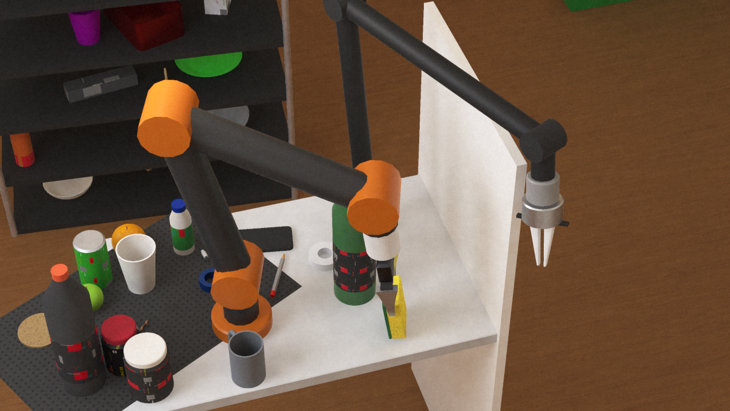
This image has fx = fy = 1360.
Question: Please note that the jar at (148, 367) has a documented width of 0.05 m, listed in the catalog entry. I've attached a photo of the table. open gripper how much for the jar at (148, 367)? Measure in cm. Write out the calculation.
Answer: True size ≈ 5.0 cm (given)
No estimate is needed, so the answer is 5.0 cm.
